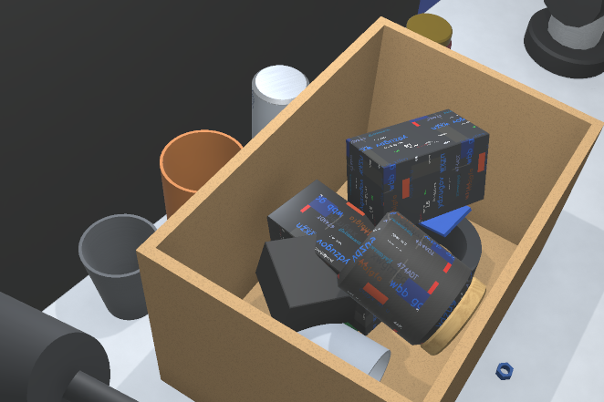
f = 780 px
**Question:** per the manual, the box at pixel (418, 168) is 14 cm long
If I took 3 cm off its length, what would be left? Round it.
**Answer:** 11 cm.

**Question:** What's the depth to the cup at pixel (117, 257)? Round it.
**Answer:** 82 cm.

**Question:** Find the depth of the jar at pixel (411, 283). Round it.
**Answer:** 62 cm.

